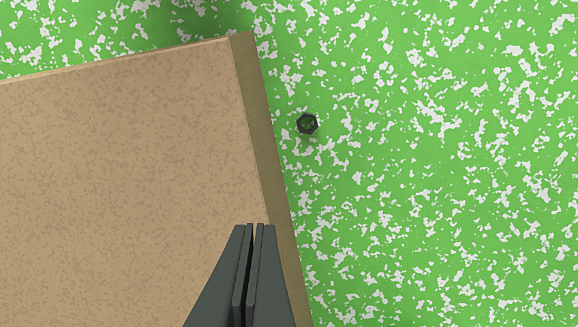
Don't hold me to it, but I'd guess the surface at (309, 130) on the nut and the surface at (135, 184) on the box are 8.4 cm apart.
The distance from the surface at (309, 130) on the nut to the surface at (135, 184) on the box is 10.3 cm.
